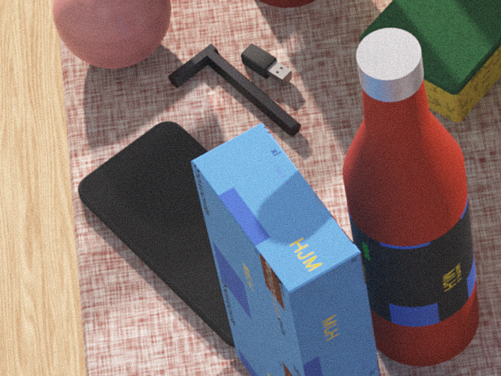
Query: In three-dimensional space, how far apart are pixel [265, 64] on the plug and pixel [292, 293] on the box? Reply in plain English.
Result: Straight line: 1 ft.
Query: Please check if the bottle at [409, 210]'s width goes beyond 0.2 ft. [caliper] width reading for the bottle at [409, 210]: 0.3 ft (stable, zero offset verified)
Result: yep
